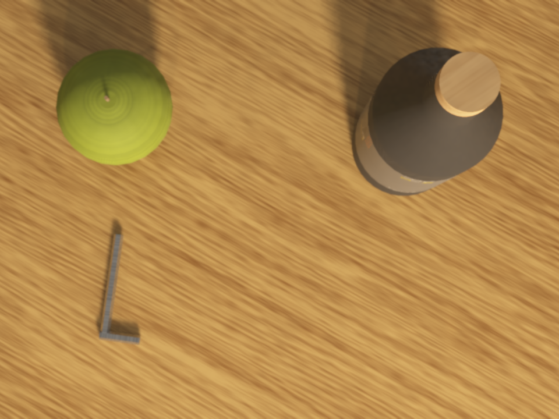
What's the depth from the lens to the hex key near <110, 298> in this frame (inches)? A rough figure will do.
36 inches
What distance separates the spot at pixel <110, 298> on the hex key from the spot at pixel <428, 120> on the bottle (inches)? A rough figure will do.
13 inches
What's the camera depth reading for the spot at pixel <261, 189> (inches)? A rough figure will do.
36 inches
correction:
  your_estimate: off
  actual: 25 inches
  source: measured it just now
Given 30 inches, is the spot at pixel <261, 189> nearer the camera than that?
yes
